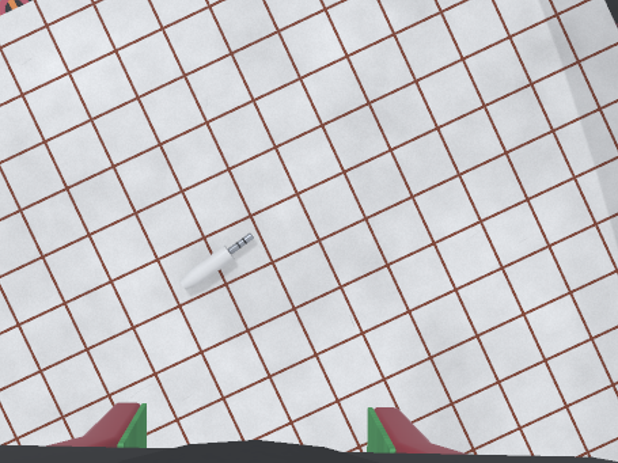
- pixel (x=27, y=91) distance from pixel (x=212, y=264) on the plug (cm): 12.5
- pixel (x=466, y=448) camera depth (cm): 39.2
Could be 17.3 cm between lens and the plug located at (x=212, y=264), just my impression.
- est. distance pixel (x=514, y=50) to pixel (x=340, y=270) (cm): 13.8
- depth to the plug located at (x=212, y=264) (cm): 36.8
